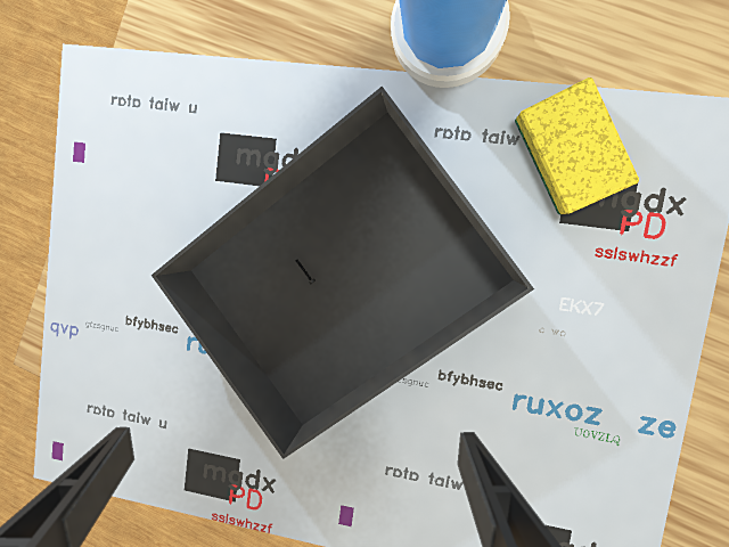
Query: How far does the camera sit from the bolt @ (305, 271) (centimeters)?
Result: 42.1 cm
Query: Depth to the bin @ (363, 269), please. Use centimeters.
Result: 41.8 cm
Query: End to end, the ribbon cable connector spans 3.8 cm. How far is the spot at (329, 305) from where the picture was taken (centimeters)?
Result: 42.4 cm
